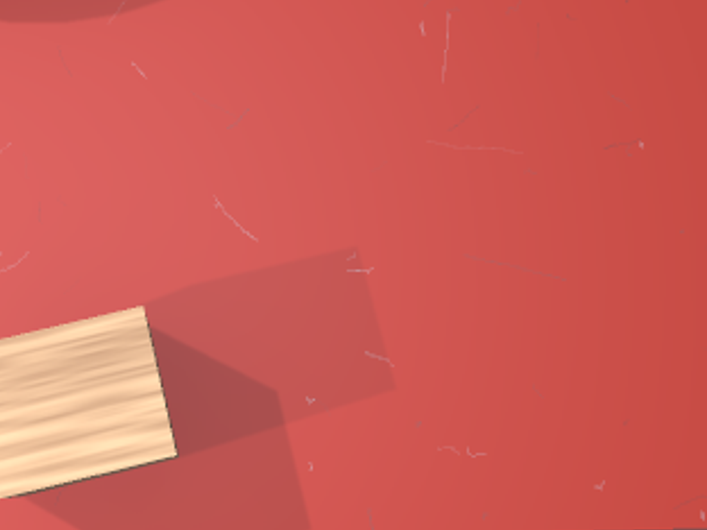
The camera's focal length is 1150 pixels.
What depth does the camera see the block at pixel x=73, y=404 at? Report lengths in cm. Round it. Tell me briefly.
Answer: The distance from the camera to the block at pixel x=73, y=404 is 25 cm.
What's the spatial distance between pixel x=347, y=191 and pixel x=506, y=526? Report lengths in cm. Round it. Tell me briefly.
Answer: The Euclidean distance from pixel x=347, y=191 to pixel x=506, y=526 measures 9 cm.
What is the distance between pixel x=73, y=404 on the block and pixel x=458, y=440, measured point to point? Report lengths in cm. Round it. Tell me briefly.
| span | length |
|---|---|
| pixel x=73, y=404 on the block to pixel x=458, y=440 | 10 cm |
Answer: From pixel x=73, y=404 on the block to pixel x=458, y=440 it is 10 cm.
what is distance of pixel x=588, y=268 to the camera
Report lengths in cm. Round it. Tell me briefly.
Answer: The camera is separated from pixel x=588, y=268 by 31 cm.
